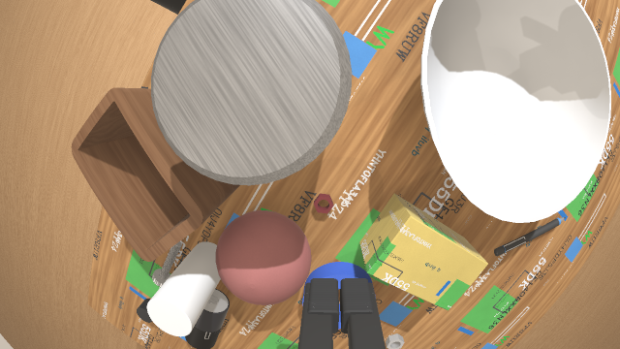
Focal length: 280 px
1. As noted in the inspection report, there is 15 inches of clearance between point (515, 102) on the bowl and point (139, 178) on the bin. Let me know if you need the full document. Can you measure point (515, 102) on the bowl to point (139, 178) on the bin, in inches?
15 inches.
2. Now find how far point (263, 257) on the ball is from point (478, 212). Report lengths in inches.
9 inches.
